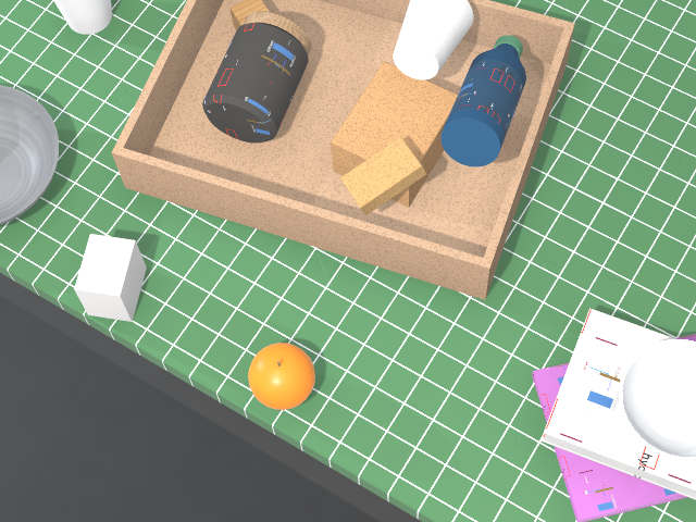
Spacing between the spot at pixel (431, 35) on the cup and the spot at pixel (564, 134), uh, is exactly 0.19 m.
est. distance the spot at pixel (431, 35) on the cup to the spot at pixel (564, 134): 0.19 m
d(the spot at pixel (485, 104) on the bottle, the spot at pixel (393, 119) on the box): 0.11 m
